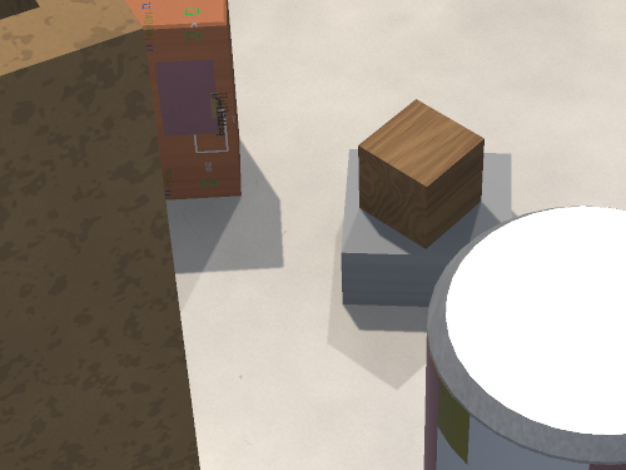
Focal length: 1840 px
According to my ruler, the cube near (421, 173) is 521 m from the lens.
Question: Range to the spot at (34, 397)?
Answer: 354 millimetres

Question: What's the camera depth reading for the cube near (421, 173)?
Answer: 521 m can't be right. It looks like about 521 millimetres.

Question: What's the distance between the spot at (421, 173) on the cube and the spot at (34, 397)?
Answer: 193 millimetres

